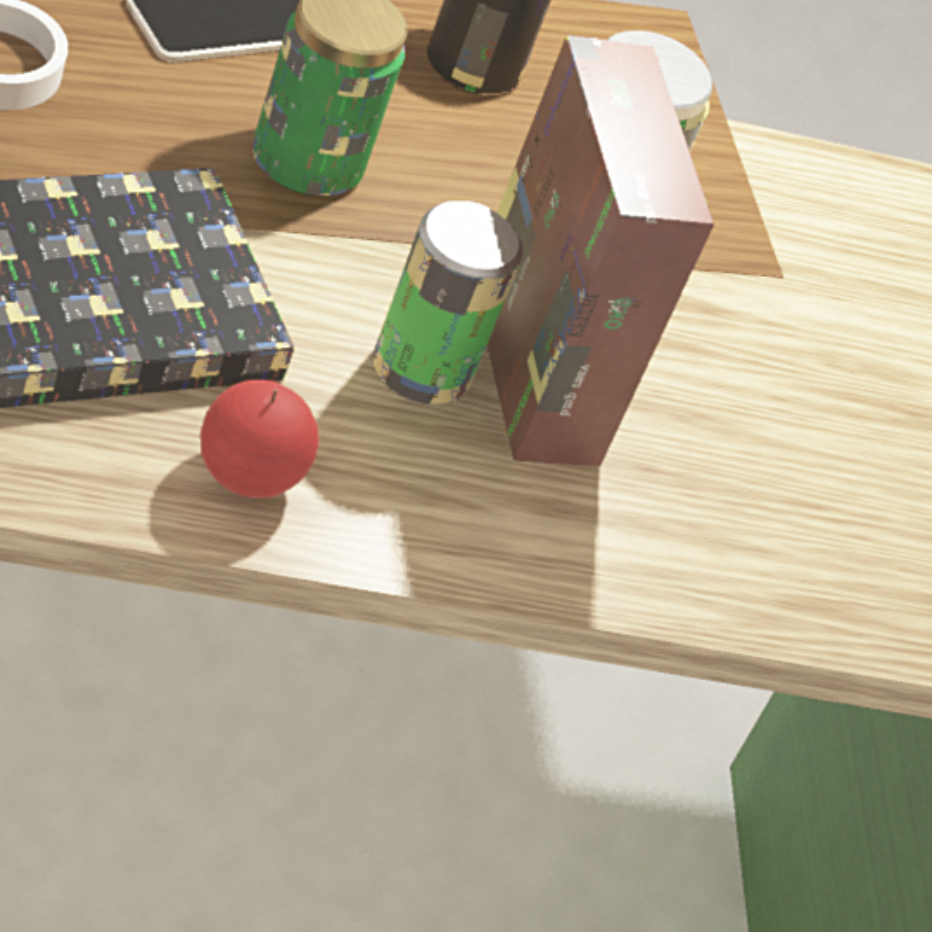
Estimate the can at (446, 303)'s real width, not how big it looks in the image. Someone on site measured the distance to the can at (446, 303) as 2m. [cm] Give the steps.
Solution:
Depth = 200.0 cm (as stated)
Edges: (398, 285), (495, 321)
Size in pixels = sqrt((495 - 398)^2 + (321 - 285)^2) = 103 px
Focal length: about 2460 px
Real size = depth * size in pixels / focal length = 200.0 * 103 / 2460 = 8.4 cm
